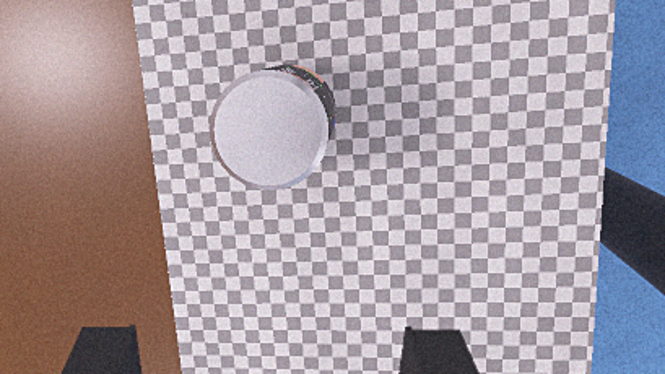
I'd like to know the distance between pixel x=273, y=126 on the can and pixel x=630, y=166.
The distance from pixel x=273, y=126 on the can to pixel x=630, y=166 is 96.9 centimetres.

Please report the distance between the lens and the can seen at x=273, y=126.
The distance between the lens and the can seen at x=273, y=126 is 34.1 centimetres.

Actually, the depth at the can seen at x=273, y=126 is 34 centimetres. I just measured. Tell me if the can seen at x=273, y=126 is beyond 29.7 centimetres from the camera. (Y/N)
Y

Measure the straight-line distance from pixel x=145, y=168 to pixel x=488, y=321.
The segment joining pixel x=145, y=168 and pixel x=488, y=321 has a length of 31.1 centimetres.

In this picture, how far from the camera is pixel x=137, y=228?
Along the camera's viewing axis, pixel x=137, y=228 is 47.7 centimetres out.

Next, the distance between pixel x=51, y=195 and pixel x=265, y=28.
Measured point to point, pixel x=51, y=195 and pixel x=265, y=28 are 23.9 centimetres apart.

